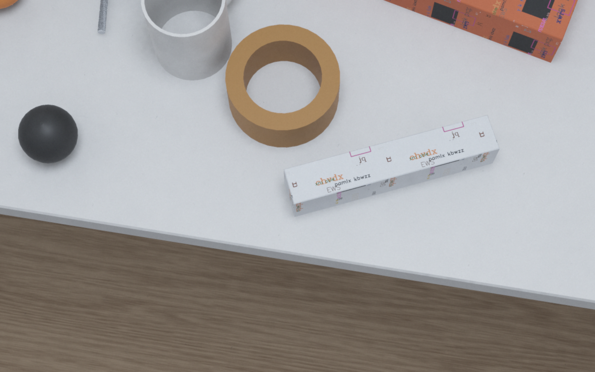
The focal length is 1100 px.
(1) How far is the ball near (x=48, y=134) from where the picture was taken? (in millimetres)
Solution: 1040 millimetres
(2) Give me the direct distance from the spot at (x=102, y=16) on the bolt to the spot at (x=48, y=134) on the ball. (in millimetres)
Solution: 156 millimetres
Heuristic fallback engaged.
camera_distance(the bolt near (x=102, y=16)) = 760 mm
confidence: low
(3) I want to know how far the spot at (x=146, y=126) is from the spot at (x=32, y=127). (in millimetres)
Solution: 115 millimetres
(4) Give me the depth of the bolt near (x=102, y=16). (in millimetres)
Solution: 1127 millimetres
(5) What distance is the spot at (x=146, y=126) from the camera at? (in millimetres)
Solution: 1100 millimetres
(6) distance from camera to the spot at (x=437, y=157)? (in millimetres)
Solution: 1041 millimetres
